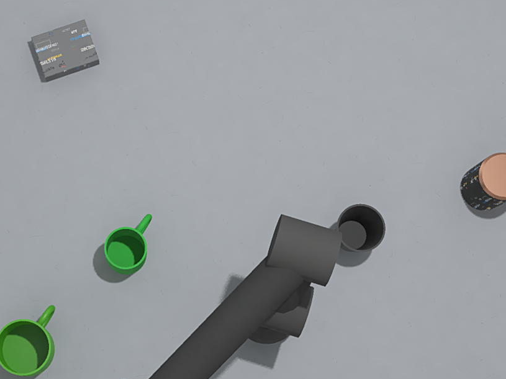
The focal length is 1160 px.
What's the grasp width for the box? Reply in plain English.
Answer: The box: about 9 centimetres.
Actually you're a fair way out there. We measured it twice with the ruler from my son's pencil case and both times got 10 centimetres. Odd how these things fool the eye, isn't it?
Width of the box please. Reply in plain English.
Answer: 10 centimetres wide.
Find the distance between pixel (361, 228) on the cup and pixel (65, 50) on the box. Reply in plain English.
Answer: Straight line: 61 centimetres.
